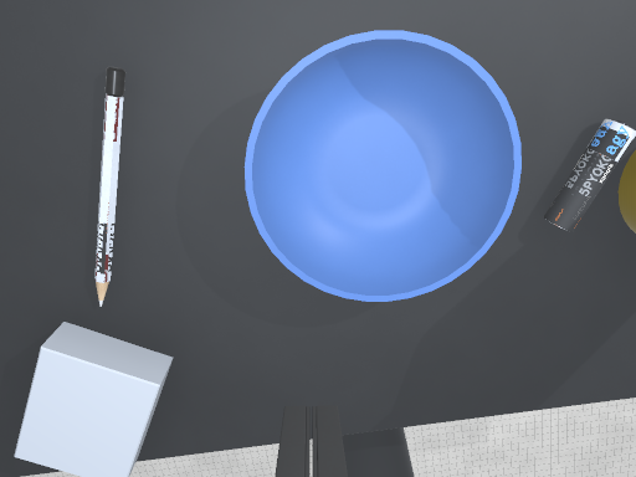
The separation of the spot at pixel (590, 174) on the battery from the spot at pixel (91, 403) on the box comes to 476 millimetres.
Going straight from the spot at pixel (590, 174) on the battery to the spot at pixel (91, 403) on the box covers 476 millimetres.
